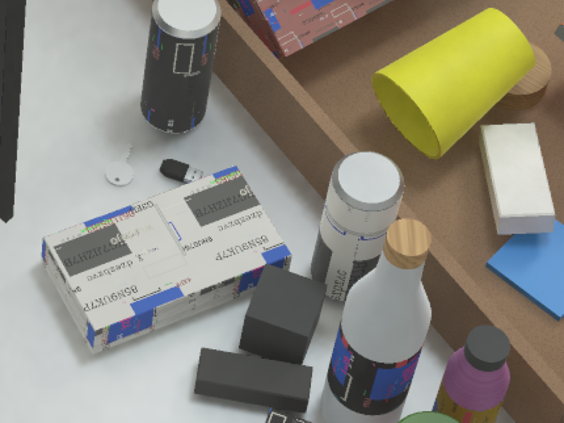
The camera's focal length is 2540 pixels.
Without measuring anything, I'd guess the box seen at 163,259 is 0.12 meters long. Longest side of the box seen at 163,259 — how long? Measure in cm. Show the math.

Distance ≈ 193.7 cm
Endpoints: (61, 298), (268, 218)
Size in the image = √((268 − 61)² + (298 − 218)²) = 222 px
Real size = distance × size in the image / focal length = 193.7 × 222 / 2540 = 16.9 cm
